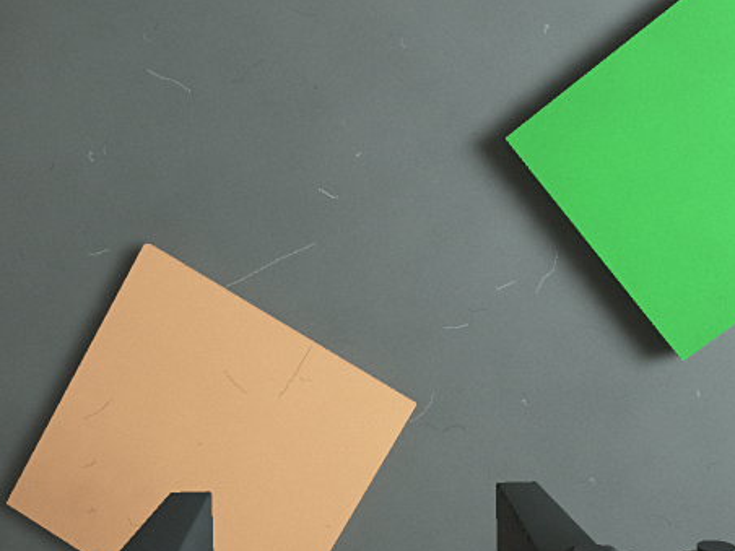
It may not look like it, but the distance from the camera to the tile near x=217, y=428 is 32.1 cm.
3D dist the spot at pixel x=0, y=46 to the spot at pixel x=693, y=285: 24.9 cm
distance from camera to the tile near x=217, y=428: 32.1 cm
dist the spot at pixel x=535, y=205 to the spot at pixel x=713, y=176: 5.5 cm
